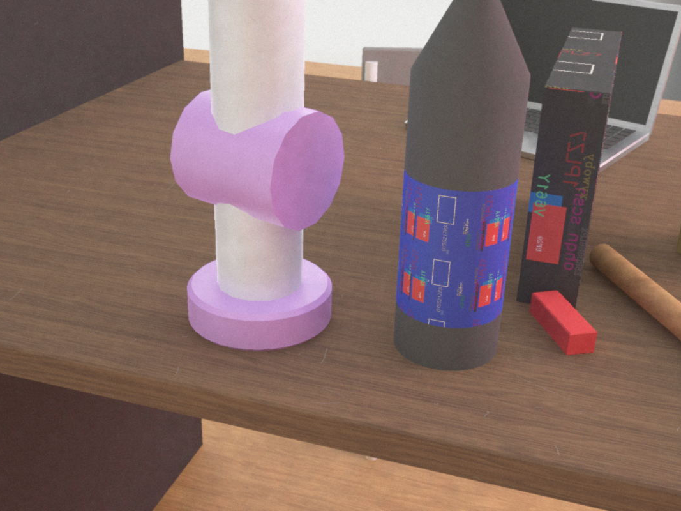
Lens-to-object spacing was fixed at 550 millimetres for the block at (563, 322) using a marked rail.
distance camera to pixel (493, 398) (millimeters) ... 501
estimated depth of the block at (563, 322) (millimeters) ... 550
